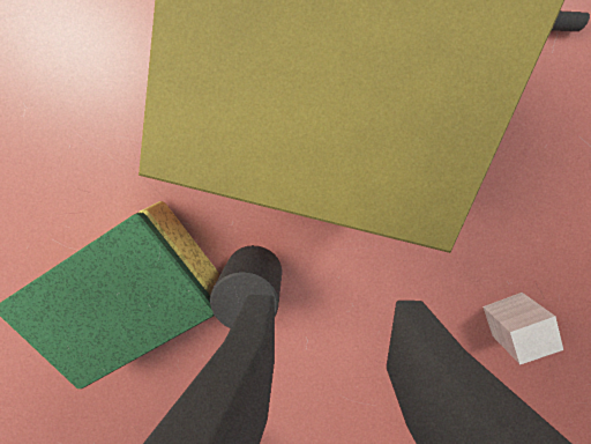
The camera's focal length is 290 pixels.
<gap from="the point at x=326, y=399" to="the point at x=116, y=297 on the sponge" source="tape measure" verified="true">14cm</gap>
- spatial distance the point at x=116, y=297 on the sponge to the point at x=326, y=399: 14cm.
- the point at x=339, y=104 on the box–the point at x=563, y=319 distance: 19.5cm.
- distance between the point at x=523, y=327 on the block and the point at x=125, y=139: 21.5cm.
